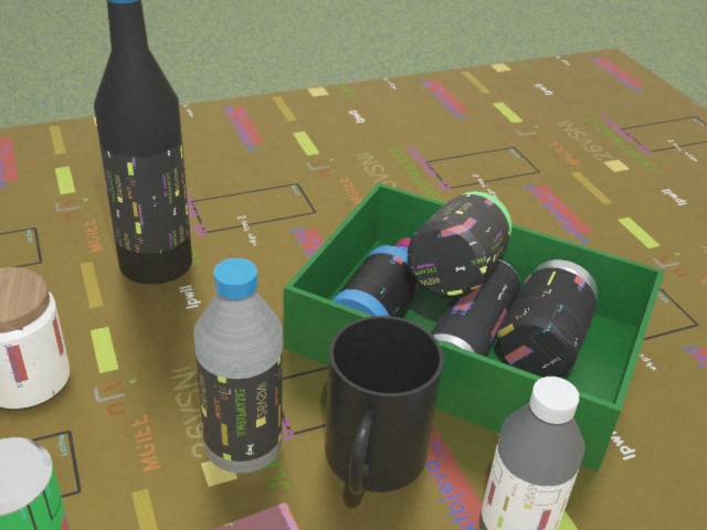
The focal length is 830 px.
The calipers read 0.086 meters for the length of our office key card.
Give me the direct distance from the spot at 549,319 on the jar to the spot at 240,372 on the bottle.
0.283 meters.

